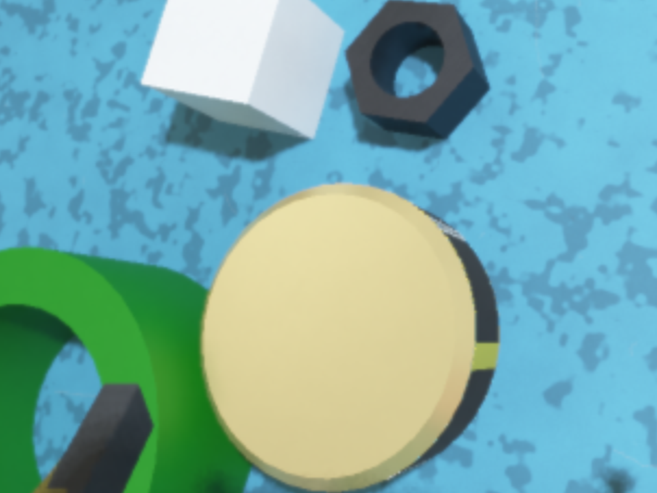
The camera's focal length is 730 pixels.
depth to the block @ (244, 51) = 226 millimetres.
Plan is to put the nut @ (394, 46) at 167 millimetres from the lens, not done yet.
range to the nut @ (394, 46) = 236 millimetres.
